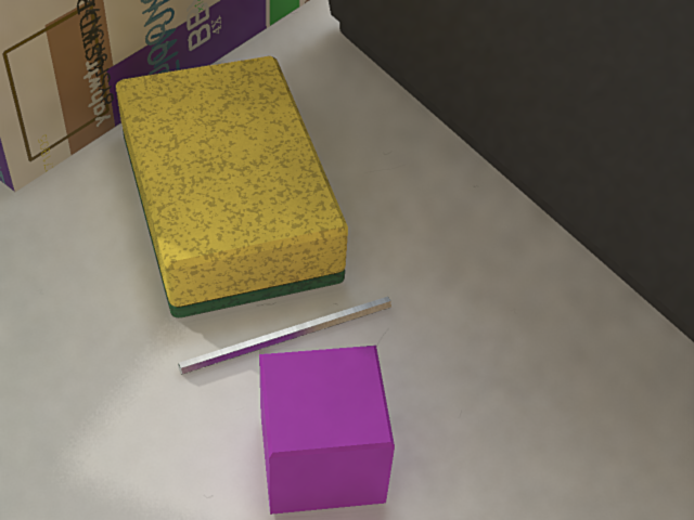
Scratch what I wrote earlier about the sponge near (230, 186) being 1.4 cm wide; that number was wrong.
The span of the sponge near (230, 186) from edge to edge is 6.7 cm.
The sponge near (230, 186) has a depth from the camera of 39.7 cm.
